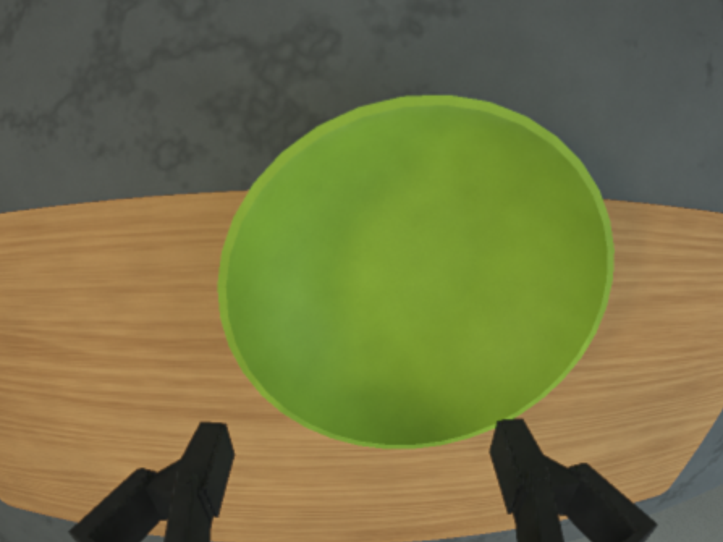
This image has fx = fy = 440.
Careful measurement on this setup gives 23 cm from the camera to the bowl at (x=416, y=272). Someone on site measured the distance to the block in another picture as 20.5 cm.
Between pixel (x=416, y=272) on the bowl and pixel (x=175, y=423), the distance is 20.2 cm.
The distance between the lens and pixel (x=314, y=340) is 23.3 cm.
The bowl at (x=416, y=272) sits 23 cm from the camera.
